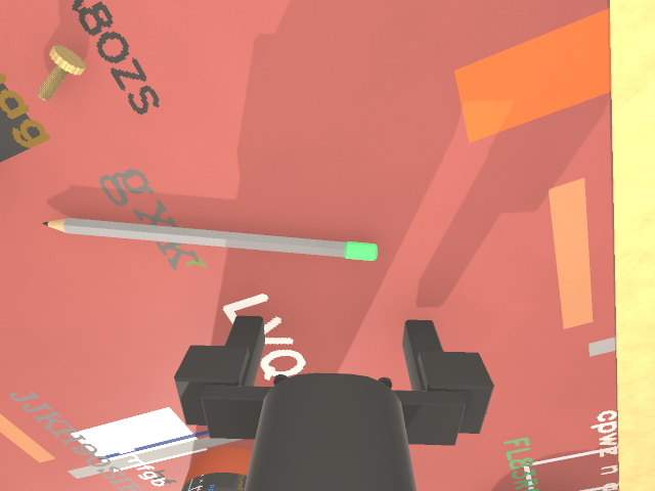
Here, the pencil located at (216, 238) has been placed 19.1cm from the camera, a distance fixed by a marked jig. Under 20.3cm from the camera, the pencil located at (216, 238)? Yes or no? Yes.
